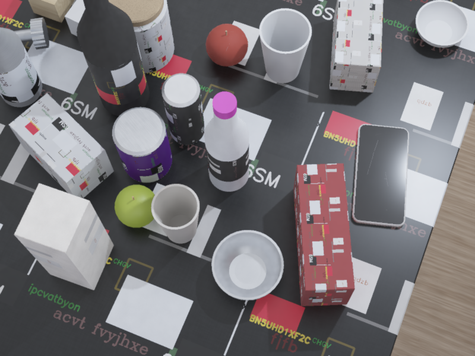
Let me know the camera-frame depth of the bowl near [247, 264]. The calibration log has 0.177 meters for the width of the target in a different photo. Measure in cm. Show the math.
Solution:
Real size ≈ 9.9 cm
Opposite edges: (212, 265), (283, 265)
Size in pixels = 283 - 212 = 71 px
Focal length ≈ 800 px
Distance = focal length · real size / size in pixels = 800 · 9.9 / 71 = 111.5 cm
